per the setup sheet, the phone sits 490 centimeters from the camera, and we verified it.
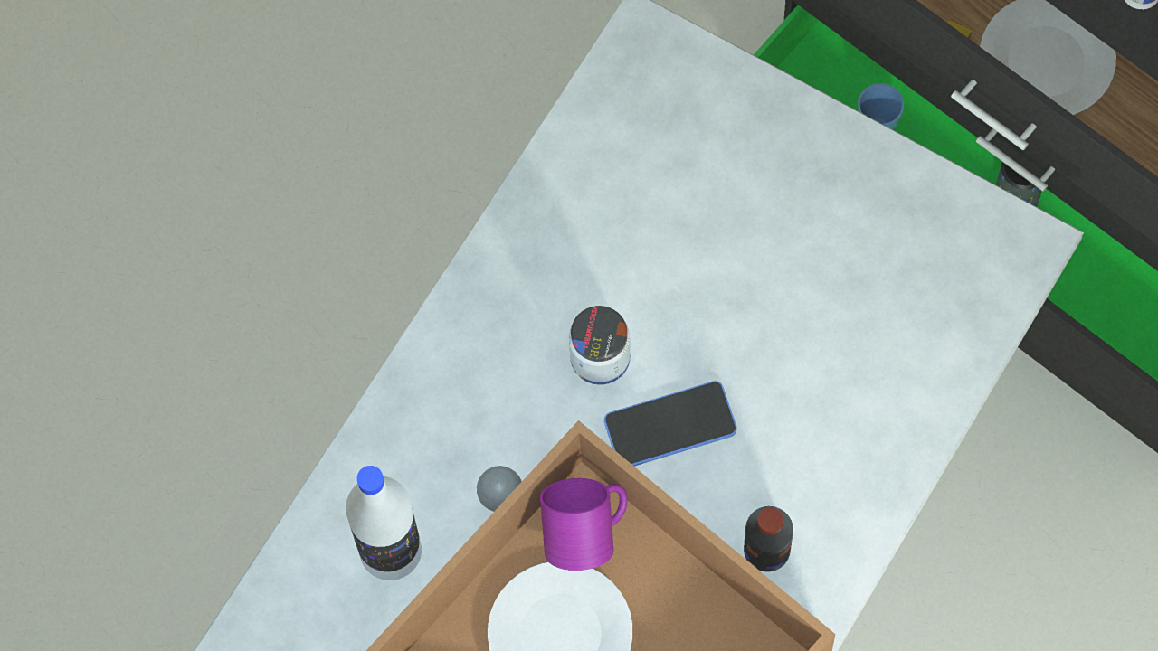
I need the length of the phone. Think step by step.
Depth ≈ 490.0 cm (given)
Edges: (611, 442), (729, 406)
Size in pixels = √((729 - 611)² + (442 - 406)²) = 123 px
Focal length ≈ 3230 px
Real size = depth × size in pixels / focal length = 490.0 × 123 / 3230 = 18.7 cm
